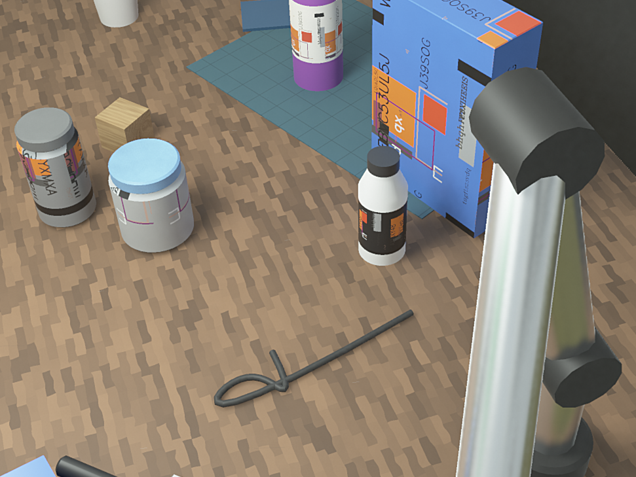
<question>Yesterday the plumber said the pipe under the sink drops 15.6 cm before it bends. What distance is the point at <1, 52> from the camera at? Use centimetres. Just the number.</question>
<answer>125.3</answer>
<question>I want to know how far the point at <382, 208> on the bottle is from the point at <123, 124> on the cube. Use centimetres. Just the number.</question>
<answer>32.9</answer>
